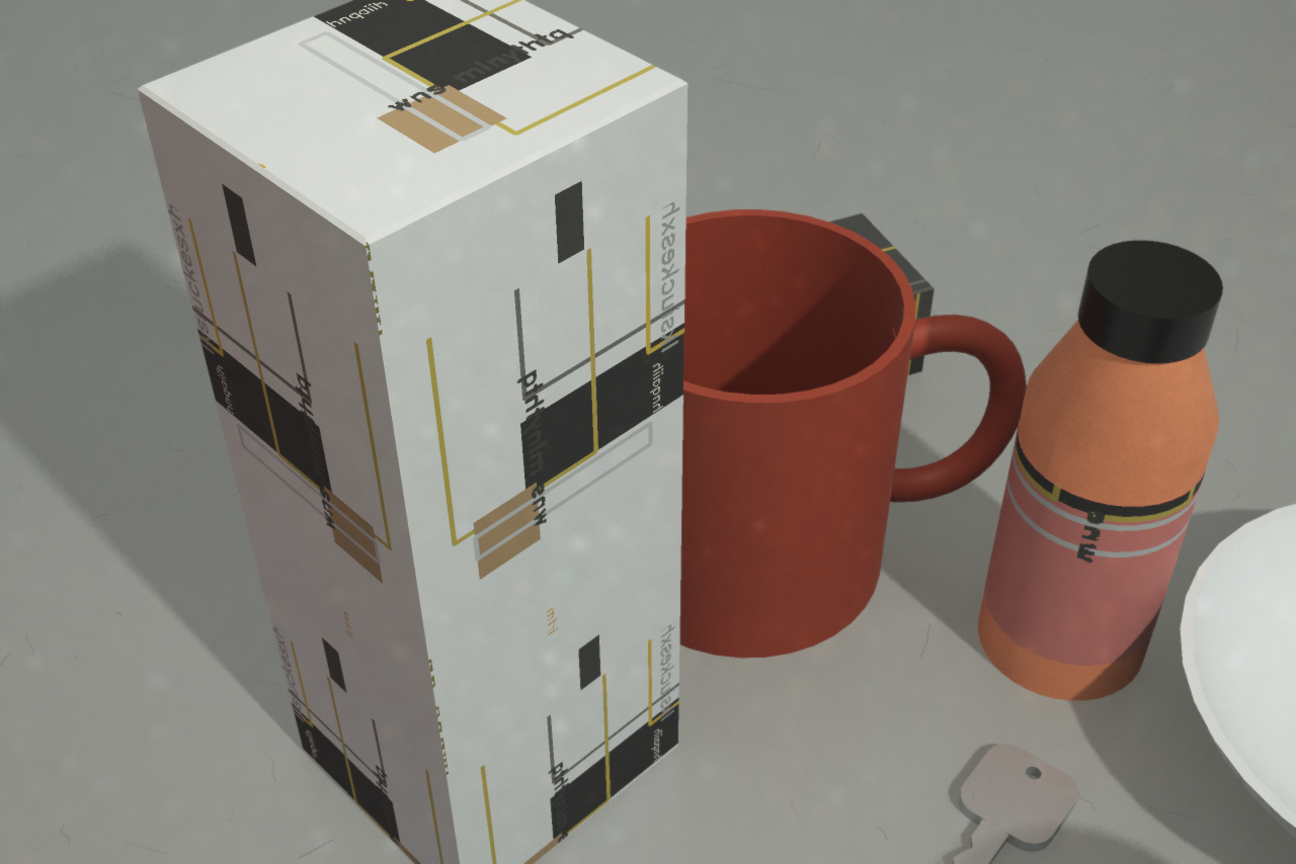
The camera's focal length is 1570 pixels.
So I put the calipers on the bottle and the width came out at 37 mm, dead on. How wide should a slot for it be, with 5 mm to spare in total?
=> 42 mm.
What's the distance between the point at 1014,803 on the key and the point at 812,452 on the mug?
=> Around 85 mm.
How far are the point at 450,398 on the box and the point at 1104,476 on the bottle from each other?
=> Around 140 mm.
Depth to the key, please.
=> Around 324 mm.
